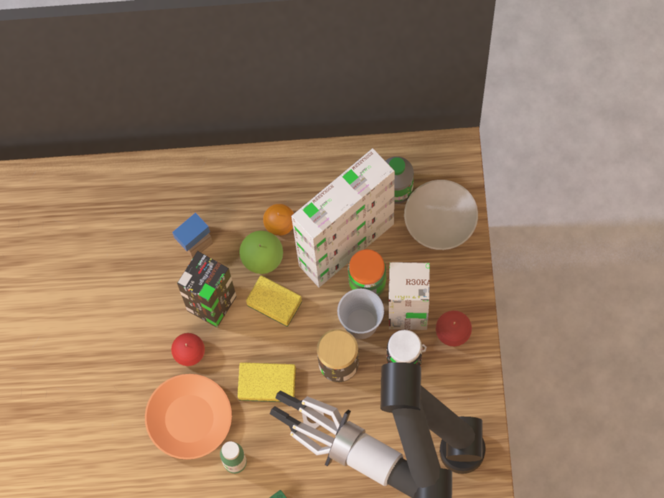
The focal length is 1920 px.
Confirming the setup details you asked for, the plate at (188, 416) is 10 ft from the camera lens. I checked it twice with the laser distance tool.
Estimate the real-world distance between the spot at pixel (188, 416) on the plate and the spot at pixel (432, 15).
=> 2.5 ft
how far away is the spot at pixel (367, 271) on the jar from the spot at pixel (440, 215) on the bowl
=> 0.6 ft
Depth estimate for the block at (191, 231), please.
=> 10.1 ft
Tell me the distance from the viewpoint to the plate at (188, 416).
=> 10 ft
